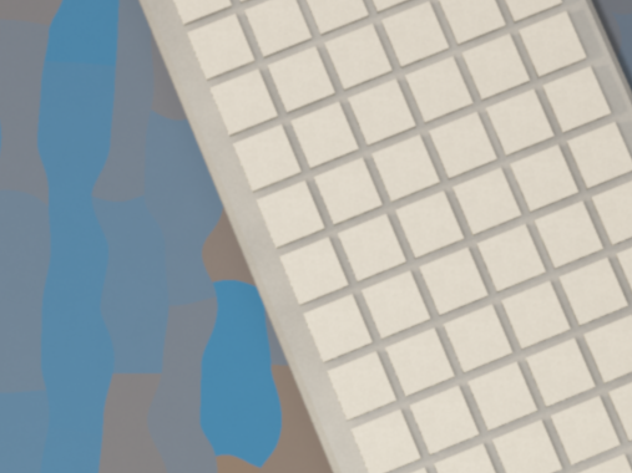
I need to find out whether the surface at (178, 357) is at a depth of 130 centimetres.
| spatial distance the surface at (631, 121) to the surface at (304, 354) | 12.4 centimetres |
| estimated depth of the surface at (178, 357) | 82.4 centimetres |
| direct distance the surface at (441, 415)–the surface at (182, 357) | 8.3 centimetres |
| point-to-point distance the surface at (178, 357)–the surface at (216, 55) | 9.4 centimetres |
